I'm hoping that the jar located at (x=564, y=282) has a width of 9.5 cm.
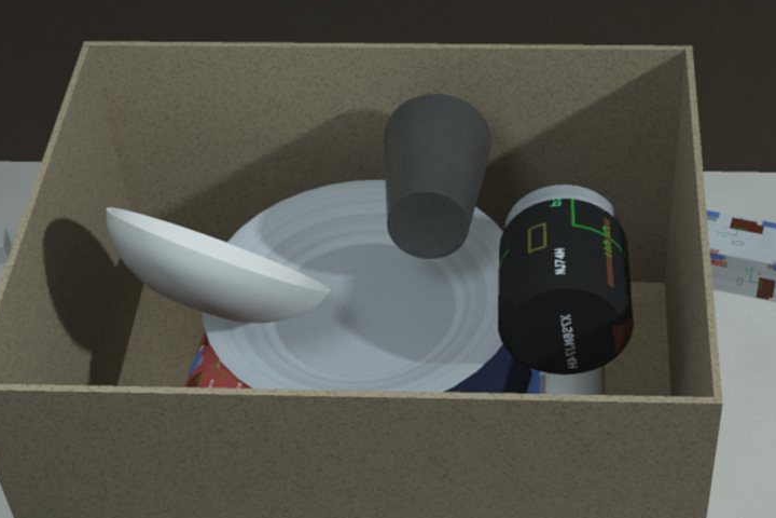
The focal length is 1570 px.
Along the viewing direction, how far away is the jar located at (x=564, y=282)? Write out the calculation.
True size: about 7.6 cm
Edge pixels: (499, 279), (629, 279)
Size in the image = 629 - 499 = 130 px
Distance = focal length * true size / size in the image = 1570 * 7.6 / 130 = 91.8 cm
